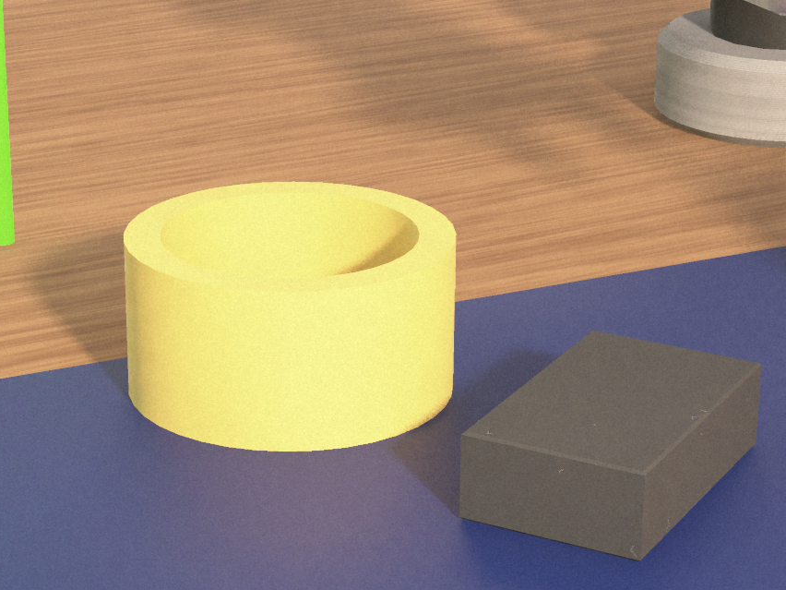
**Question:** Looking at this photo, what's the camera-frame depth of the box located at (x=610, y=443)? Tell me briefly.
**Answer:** Close to 62.4 centimeters.

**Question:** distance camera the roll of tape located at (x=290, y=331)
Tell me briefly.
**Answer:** About 66.8 centimeters.

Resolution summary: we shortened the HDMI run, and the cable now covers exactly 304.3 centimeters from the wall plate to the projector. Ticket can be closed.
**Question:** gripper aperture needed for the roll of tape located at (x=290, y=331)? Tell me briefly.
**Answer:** 9.5 centimeters

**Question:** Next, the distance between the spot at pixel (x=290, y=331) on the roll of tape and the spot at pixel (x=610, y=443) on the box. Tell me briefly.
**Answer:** approx 9.8 centimeters

